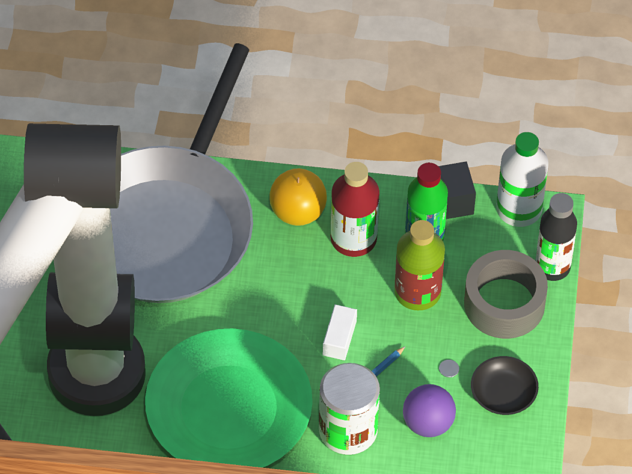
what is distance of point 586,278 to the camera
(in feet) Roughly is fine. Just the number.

16

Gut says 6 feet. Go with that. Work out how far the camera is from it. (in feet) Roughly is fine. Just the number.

16

